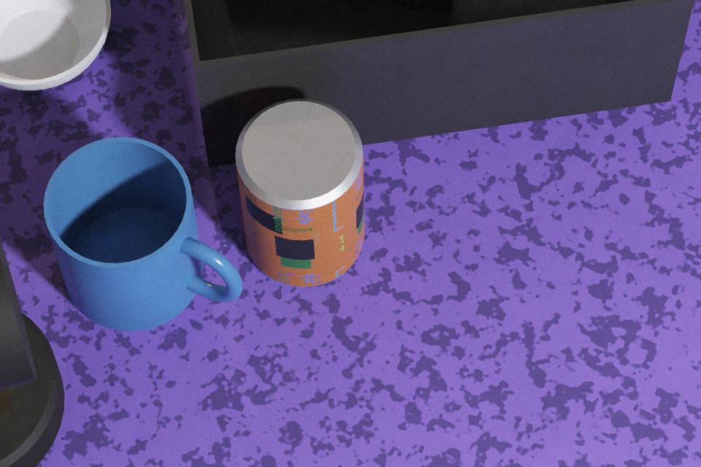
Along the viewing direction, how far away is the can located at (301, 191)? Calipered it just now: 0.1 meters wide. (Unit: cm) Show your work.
Actual size: about 10.0 cm (your figure)
Edge pixels: (240, 195), (363, 190)
Apparent size = sqrt((363 - 240)^2 + (195 - 190)^2) = 123 px
Focal length: about 2110 px
Depth = focal length * actual size / apparent size = 2110 * 10.0 / 123 = 171.5 cm
